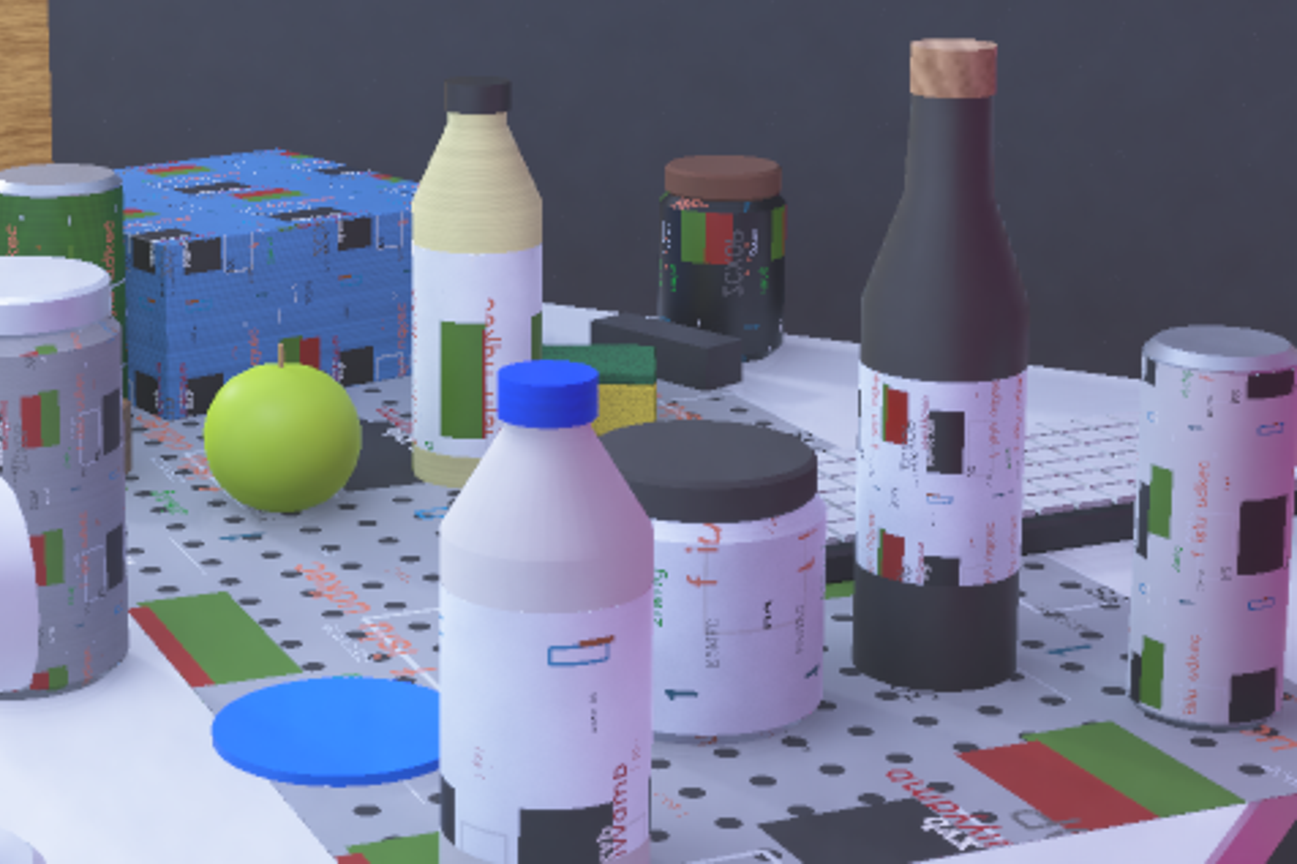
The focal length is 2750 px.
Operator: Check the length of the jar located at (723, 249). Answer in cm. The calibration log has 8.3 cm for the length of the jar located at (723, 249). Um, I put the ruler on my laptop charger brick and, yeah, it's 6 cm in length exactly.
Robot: 8.3
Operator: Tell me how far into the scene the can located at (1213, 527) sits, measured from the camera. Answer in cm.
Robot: 82.6
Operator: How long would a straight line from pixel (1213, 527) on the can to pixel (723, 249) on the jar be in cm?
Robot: 46.5
